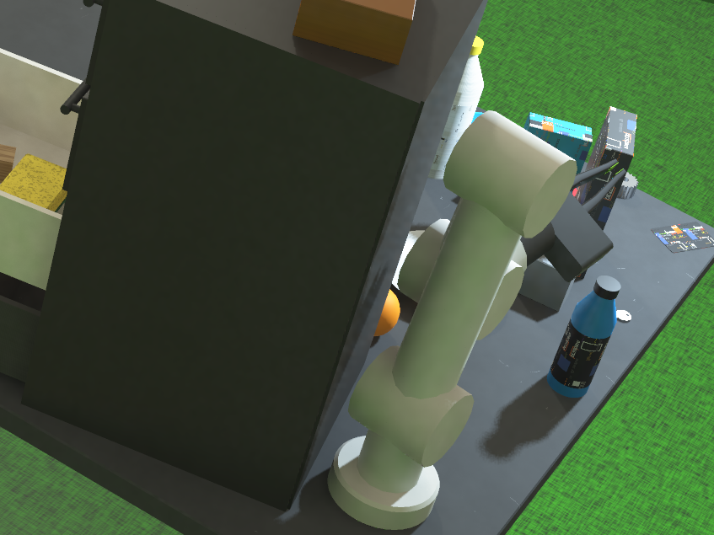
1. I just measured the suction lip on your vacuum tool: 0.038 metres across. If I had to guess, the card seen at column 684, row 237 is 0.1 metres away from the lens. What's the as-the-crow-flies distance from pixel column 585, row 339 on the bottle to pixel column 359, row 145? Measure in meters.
Approximately 0.6 metres.
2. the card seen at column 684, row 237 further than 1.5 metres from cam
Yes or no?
Yes.
